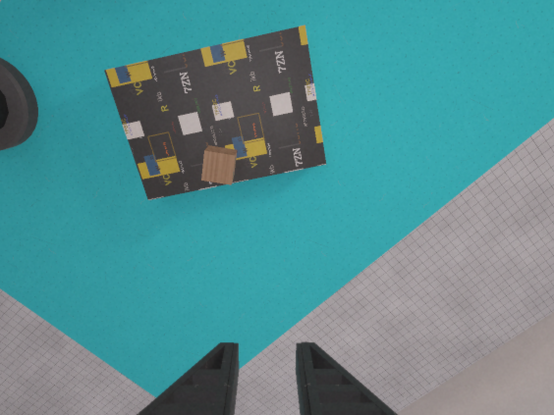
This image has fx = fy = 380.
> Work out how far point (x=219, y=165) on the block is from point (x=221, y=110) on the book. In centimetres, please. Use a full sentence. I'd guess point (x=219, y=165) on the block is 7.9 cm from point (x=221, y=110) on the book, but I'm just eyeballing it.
The direct distance between point (x=219, y=165) on the block and point (x=221, y=110) on the book works out to 5.3 cm.
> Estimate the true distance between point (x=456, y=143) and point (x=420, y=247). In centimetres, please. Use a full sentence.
A straight line from point (x=456, y=143) to point (x=420, y=247) would be 12.1 cm long.
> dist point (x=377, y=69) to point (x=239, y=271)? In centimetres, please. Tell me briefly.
Point (x=377, y=69) and point (x=239, y=271) are 26.1 cm apart.
